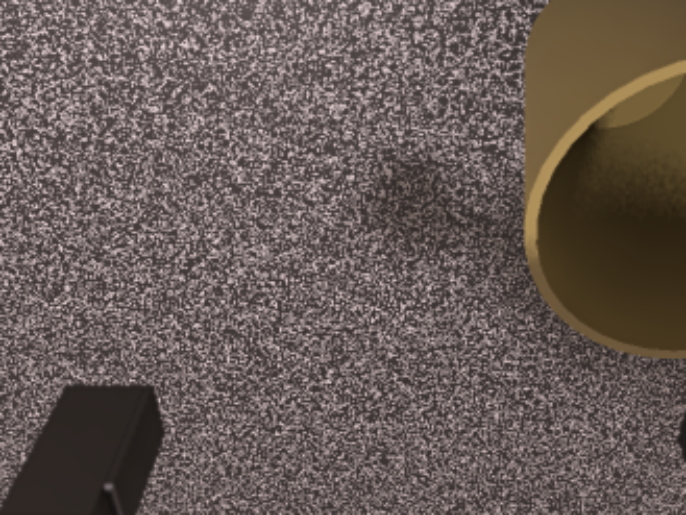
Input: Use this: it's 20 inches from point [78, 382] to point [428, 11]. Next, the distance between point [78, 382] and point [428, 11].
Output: 20 inches.
